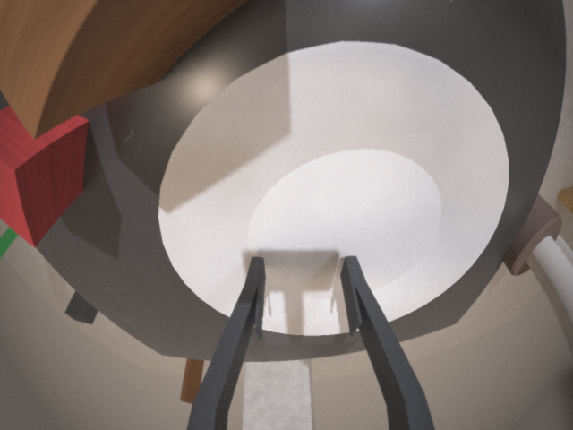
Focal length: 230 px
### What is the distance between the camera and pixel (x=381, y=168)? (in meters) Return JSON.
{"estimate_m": 0.104}

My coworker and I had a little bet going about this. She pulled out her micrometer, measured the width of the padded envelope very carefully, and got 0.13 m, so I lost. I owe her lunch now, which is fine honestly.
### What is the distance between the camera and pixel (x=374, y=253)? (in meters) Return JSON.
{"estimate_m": 0.142}

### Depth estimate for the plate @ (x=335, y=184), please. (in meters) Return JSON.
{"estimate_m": 0.109}

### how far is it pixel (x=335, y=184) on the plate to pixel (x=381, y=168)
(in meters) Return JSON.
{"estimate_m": 0.025}

